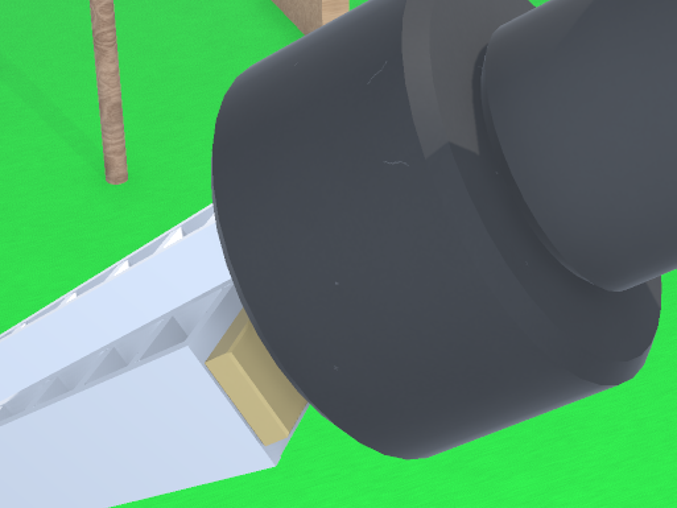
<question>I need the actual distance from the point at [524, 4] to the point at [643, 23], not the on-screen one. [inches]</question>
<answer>2.2in</answer>
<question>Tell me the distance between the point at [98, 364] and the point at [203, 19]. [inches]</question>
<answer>86.6in</answer>
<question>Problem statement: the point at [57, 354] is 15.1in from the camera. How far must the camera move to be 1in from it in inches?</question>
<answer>14.1in</answer>
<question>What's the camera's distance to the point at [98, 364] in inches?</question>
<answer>12.2in</answer>
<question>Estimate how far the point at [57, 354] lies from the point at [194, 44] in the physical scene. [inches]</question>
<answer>80.7in</answer>
